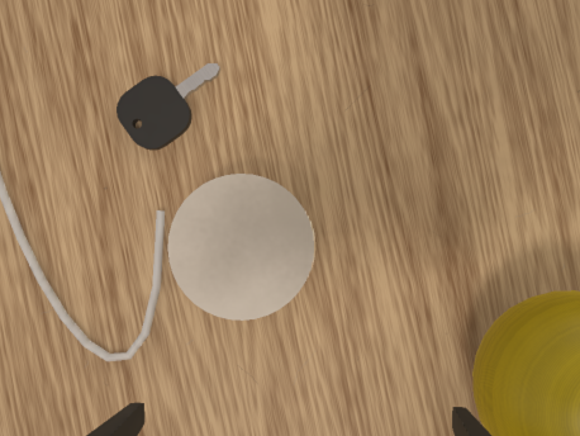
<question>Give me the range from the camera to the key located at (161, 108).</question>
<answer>around 217 millimeters</answer>
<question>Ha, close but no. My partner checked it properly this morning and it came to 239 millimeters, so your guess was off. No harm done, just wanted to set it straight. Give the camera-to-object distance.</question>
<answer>239 millimeters</answer>
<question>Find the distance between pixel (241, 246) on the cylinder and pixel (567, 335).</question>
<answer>around 124 millimeters</answer>
